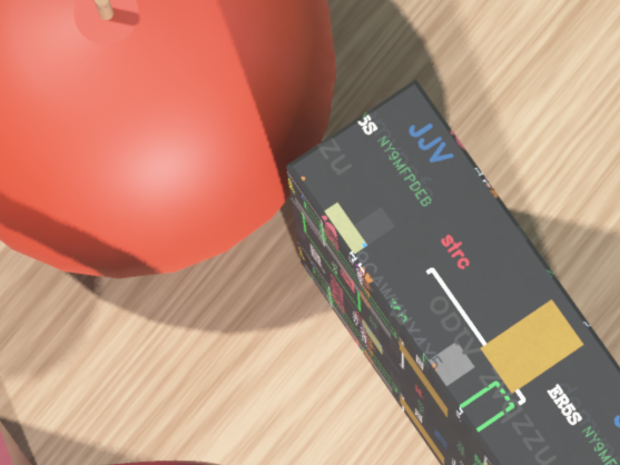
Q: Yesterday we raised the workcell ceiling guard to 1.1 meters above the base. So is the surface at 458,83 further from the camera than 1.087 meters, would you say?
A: nope
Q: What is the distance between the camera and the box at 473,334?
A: around 0.607 meters
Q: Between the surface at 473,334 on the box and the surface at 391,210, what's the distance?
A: around 0.025 meters
